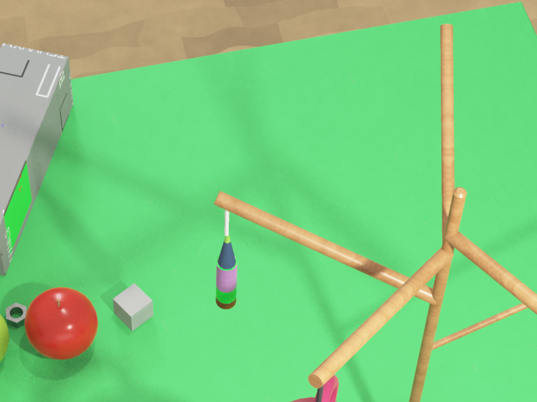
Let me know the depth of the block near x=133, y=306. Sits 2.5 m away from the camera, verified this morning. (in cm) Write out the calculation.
Distance from the camera ≈ 250.0 cm, as given
So the depth is 250.0 cm.
